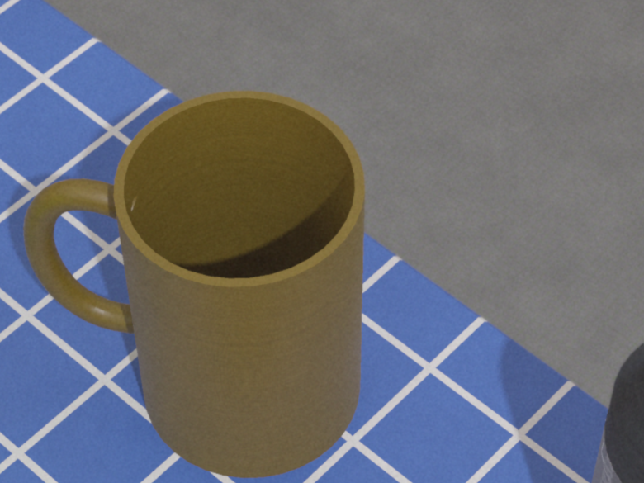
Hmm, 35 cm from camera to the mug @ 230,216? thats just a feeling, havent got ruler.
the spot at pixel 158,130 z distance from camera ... 57.5 cm
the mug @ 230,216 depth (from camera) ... 62.7 cm
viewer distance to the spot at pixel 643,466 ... 49.8 cm
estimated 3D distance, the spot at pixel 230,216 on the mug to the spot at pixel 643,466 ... 18.7 cm
